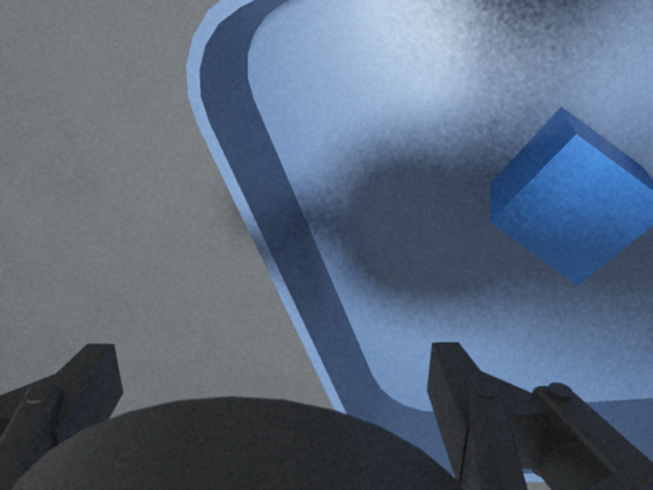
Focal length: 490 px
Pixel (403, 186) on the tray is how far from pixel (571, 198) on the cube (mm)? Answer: Approx. 69 millimeters.
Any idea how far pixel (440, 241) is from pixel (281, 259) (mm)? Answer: Approx. 69 millimeters.
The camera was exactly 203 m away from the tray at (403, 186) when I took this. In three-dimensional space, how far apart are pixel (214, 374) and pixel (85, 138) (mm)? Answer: Approx. 153 millimeters.
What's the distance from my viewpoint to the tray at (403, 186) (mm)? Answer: It looks closer to 203 millimeters, so I'd double-check that 203 m.
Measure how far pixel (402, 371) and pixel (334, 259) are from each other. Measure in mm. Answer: Approx. 71 millimeters.
